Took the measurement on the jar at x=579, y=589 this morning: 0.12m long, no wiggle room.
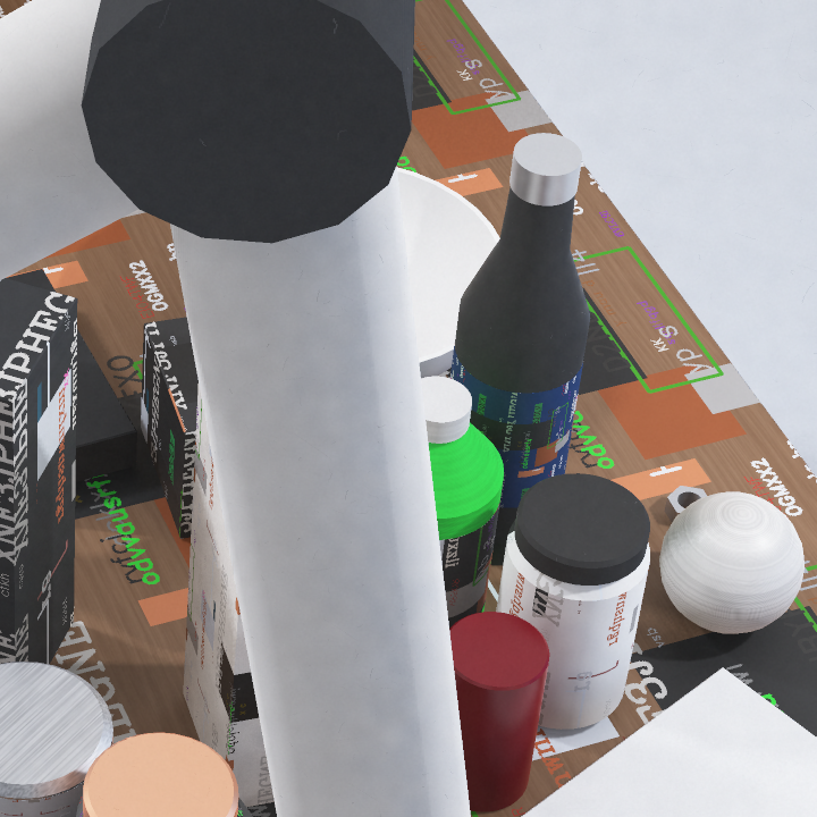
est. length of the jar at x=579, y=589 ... 0.12m
